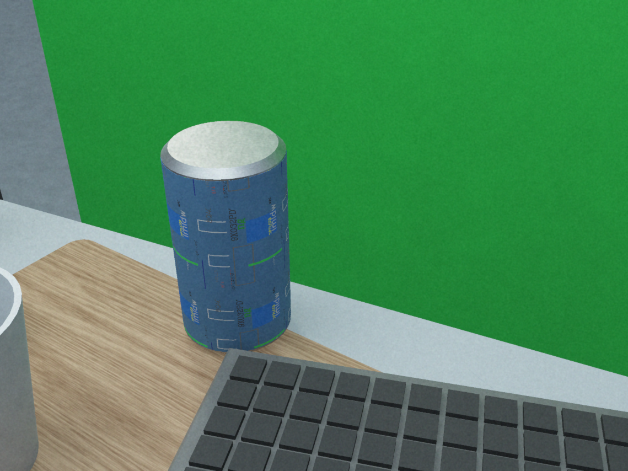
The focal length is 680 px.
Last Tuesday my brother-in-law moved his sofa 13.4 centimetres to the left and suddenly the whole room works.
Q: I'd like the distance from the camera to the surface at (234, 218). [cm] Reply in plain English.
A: 34.7 centimetres, roughly.
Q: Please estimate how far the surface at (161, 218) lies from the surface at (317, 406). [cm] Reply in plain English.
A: That's roughly 60.3 centimetres.
